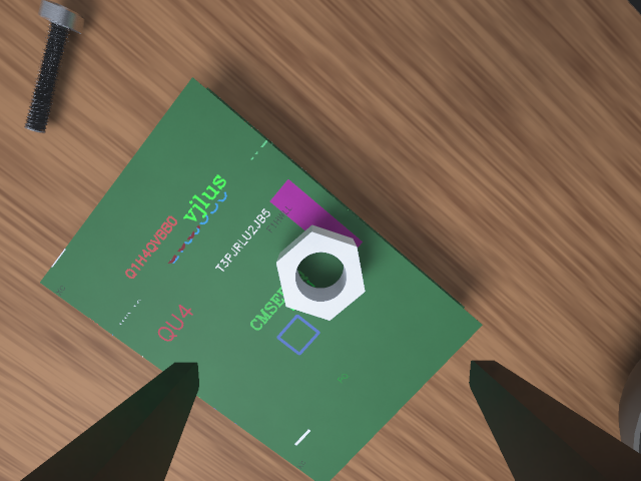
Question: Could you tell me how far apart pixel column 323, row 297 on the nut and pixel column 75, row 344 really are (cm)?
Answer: 16.3 cm.

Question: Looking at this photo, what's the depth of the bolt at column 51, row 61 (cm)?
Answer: 20.3 cm.

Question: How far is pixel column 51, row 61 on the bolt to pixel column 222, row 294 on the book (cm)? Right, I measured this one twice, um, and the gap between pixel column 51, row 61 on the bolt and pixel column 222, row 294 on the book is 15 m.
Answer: About 14.6 cm, going by the photo. Is 15 m a typo?

